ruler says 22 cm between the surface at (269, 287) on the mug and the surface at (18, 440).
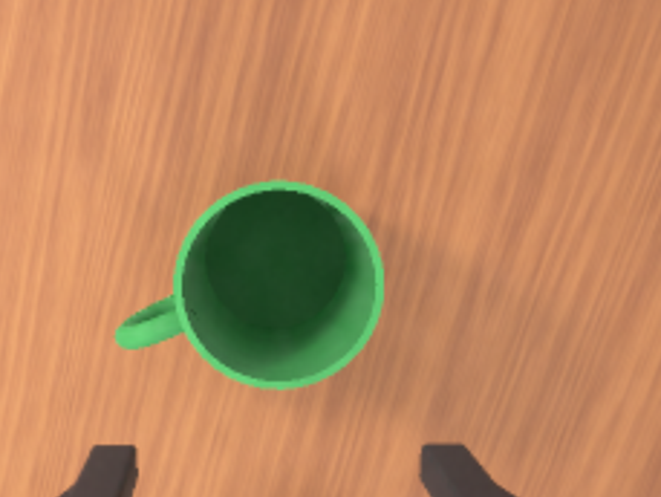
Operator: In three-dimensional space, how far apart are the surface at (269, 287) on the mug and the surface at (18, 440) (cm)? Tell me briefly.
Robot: I get 22 cm.
